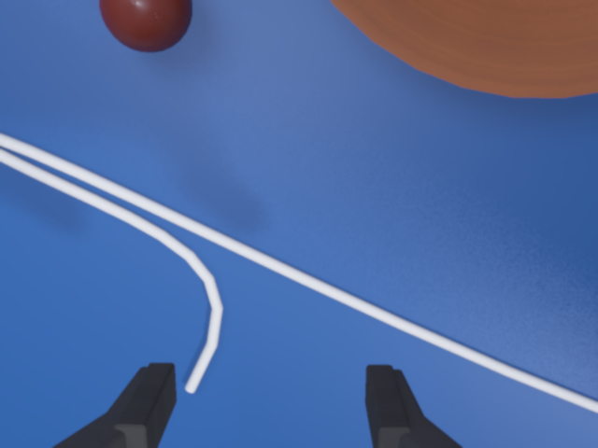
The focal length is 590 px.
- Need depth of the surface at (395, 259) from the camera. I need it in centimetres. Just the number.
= 22.1
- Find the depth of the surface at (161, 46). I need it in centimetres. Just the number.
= 18.1
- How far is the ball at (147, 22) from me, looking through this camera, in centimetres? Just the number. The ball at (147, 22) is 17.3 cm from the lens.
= 17.3
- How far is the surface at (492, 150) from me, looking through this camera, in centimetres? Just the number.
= 20.9
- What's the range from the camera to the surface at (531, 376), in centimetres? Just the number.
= 23.1
